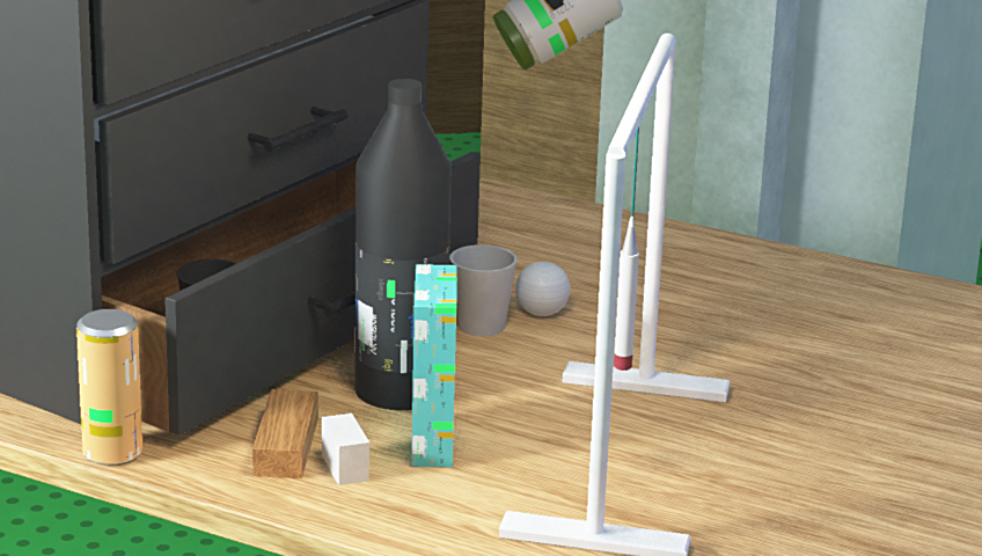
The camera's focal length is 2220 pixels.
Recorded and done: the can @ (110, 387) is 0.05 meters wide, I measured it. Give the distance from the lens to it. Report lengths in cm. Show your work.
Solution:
True size = 5.0 cm, as given
Edges: (79, 388), (140, 385)
Apparent size = √((140 - 79)² + (388 - 385)²) = 61 px
Distance = focal length × true size / apparent size = 2220 × 5.0 / 61 = 182.0 cm
